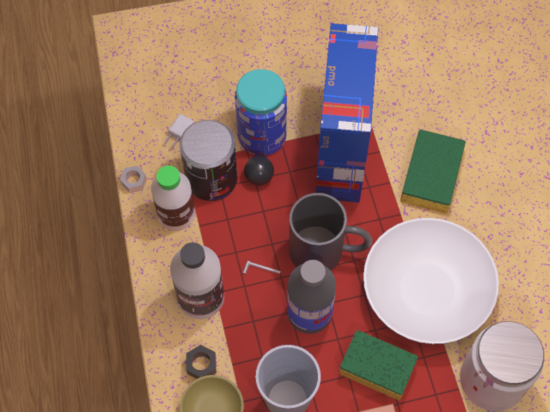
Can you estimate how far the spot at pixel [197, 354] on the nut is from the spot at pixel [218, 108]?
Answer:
about 0.38 metres
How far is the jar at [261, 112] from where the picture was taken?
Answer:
about 1.38 metres
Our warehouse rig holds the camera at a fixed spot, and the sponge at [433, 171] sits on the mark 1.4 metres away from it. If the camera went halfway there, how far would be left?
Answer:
0.7 metres
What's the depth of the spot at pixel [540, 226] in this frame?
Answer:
about 1.4 metres
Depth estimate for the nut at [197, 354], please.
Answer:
about 1.31 metres
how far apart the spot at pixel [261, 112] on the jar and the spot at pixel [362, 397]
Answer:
about 0.39 metres
